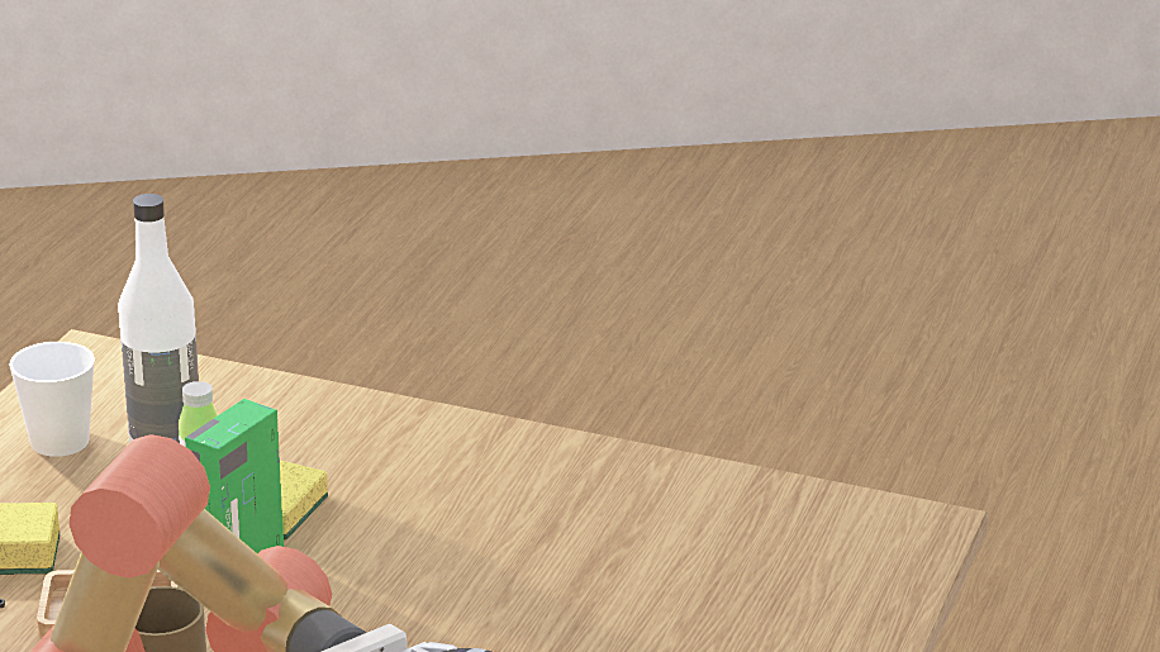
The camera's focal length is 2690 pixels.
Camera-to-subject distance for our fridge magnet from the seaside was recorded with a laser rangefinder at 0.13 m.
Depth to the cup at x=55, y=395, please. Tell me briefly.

Depth: 2.8 m.

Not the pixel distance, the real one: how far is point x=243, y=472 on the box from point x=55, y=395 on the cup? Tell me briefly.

Just about 0.3 m.

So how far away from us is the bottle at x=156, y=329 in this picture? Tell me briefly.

That's 2.7 m.

